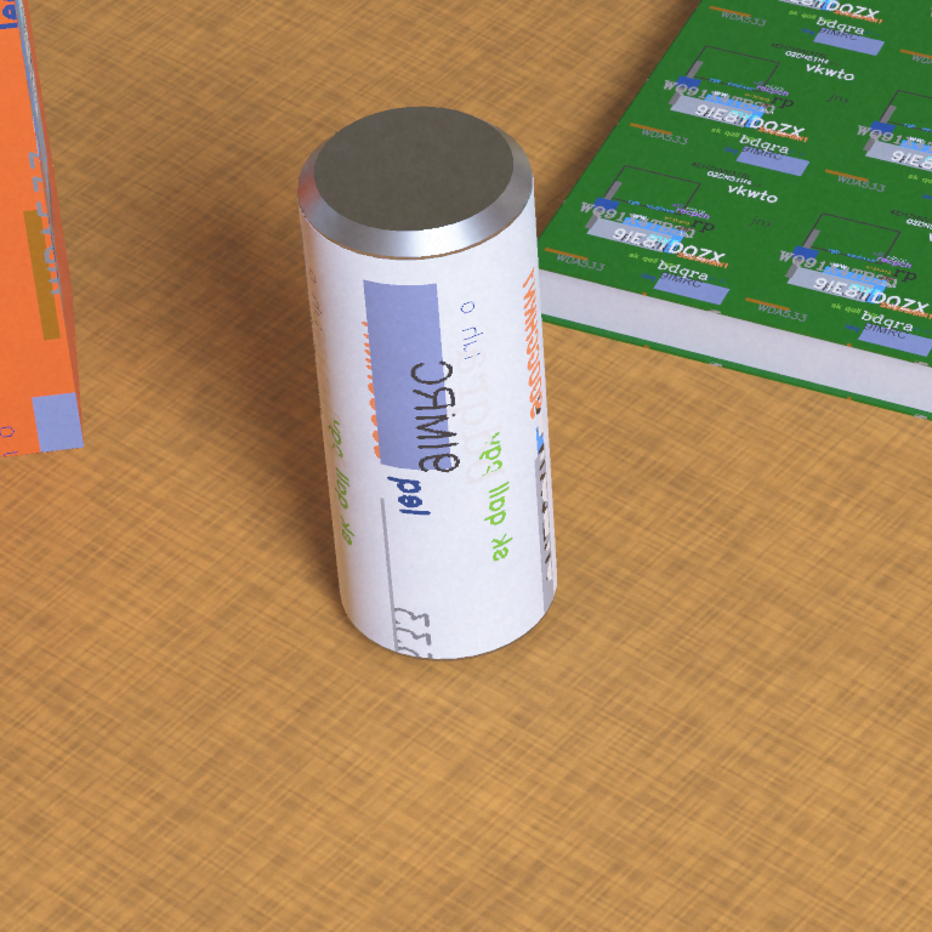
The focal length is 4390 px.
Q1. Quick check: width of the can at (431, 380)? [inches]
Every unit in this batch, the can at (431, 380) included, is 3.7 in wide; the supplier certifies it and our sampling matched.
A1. 3.7 in

